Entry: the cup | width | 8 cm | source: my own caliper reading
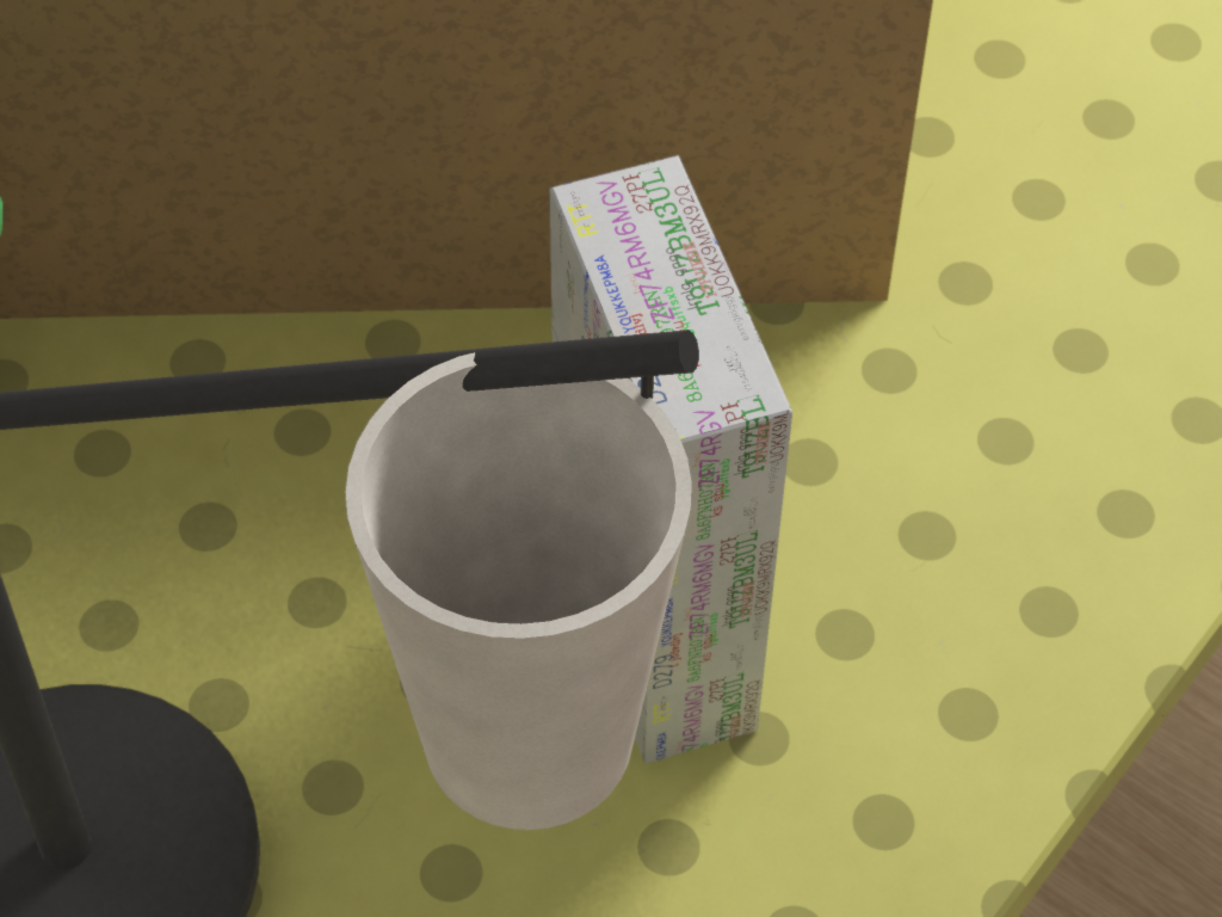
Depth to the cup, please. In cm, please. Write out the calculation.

Actual size: about 8.0 cm (your figure)
Opposite edges: (358, 552), (661, 626)
Apparent size = sqrt((661 - 358)^2 + (626 - 552)^2) = 312 px
Focal length: about 2770 px
Distance from the camera = focal length * actual size / apparent size = 2770 * 8.0 / 312 = 71.0 cm
